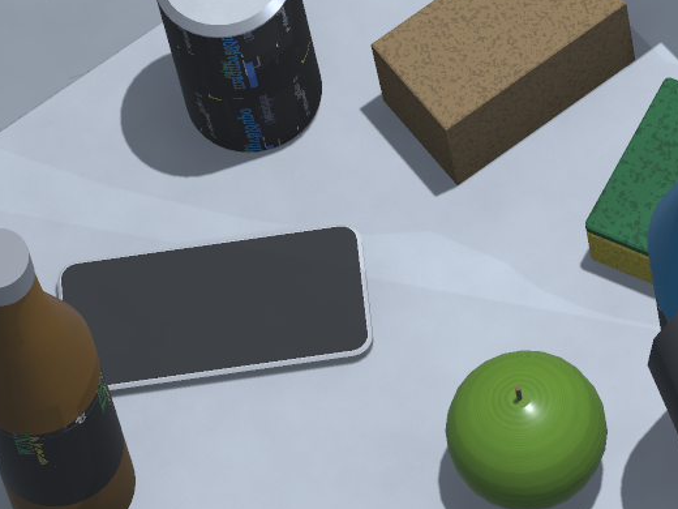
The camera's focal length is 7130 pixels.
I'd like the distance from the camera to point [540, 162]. Approx. 3.39 meters
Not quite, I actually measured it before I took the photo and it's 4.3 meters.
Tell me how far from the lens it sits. 4.3 meters
